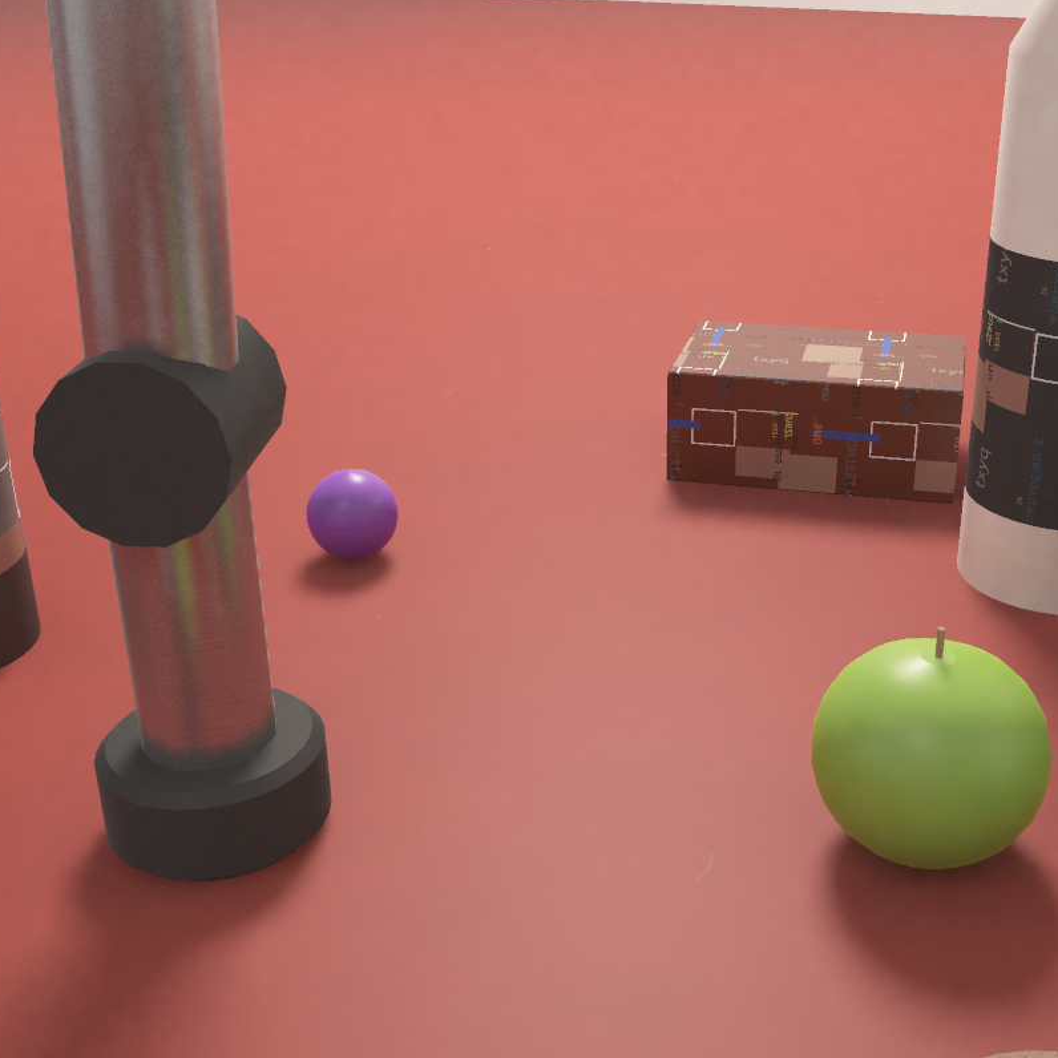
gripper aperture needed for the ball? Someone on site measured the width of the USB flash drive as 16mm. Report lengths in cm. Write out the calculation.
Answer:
Distance ≈ 68.7 cm
Edge pixels: (320, 482), (383, 545)
Size in pixels = √((383 - 320)² + (545 - 482)²) = 89 px
Focal length ≈ 1480 px
Physical size = distance × size in pixels / focal length = 68.7 × 89 / 1480 = 4.1 cm
